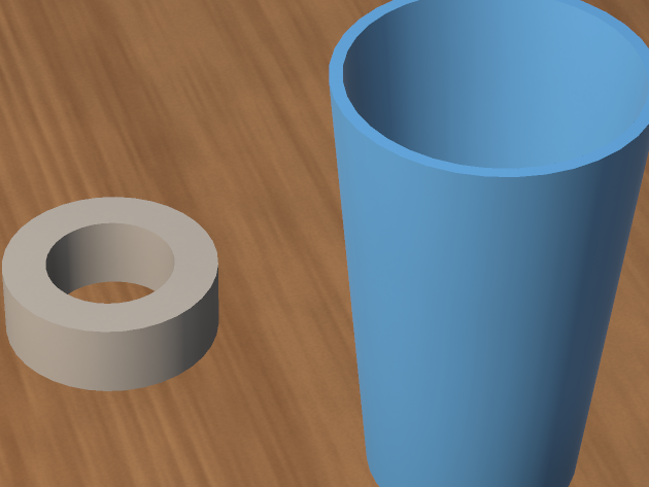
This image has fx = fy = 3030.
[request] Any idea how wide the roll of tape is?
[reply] 5.2 cm
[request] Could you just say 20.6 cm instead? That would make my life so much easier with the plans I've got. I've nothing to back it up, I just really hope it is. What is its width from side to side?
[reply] 5.2 cm
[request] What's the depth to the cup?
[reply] 64.6 cm
